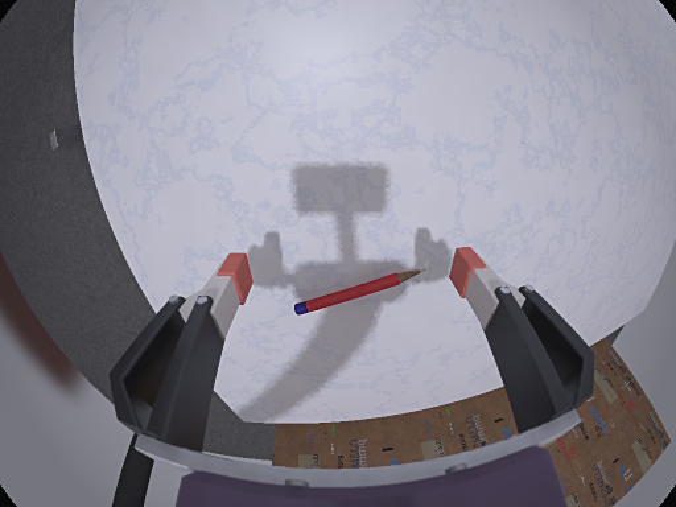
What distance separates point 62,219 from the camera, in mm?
1090
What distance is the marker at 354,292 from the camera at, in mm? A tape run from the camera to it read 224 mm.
224
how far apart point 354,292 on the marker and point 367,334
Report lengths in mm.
71
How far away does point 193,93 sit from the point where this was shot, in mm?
143
